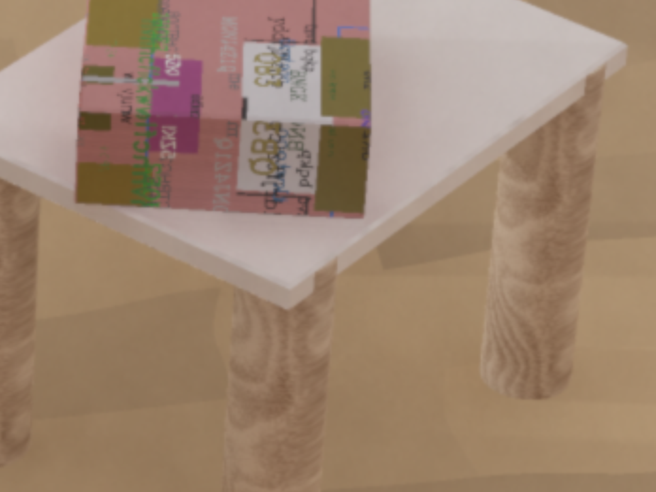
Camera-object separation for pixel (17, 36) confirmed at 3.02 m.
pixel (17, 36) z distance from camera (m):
3.02
